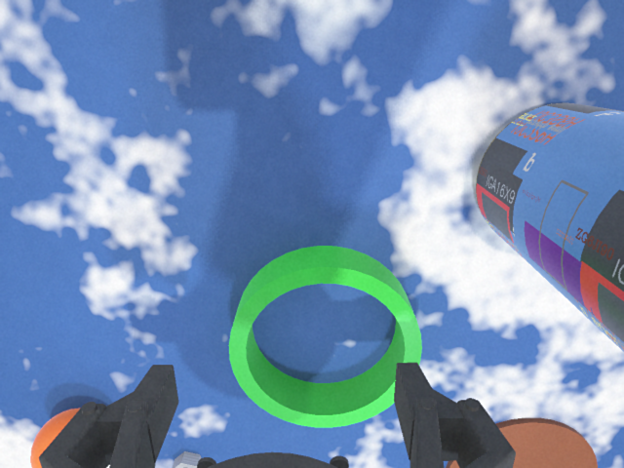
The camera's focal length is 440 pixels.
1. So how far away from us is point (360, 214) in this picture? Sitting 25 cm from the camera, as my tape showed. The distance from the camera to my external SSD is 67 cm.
The distance between the lens and point (360, 214) is 25 cm.
